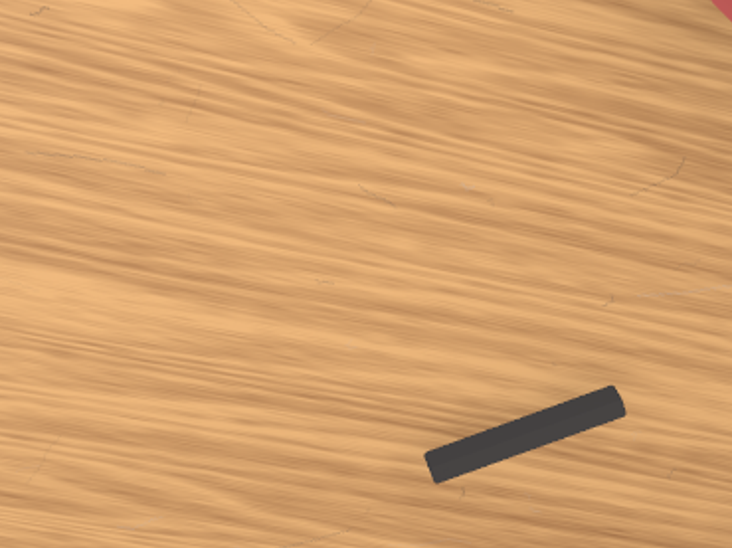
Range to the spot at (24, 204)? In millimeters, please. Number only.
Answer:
176
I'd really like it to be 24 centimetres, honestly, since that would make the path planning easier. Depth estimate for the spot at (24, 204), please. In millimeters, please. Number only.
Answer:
176
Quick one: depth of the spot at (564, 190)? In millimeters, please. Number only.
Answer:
189
